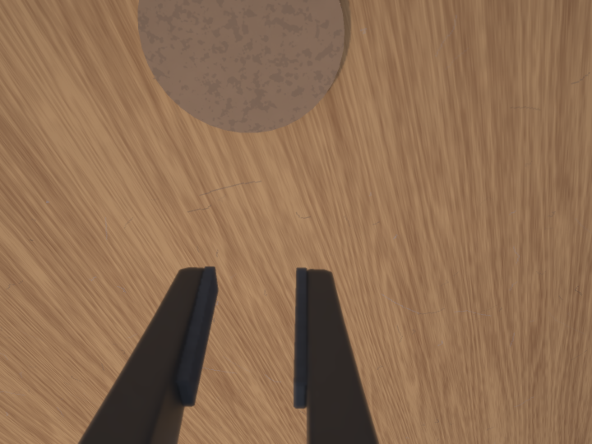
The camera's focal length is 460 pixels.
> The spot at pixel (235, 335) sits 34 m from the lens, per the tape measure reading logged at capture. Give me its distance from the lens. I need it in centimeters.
34 m can't be right. It looks like about 34 centimetres.
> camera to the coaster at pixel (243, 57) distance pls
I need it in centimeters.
21.2 centimetres
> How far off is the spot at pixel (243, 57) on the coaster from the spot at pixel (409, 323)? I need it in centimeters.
21.3 centimetres
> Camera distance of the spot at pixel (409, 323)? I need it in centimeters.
32.7 centimetres
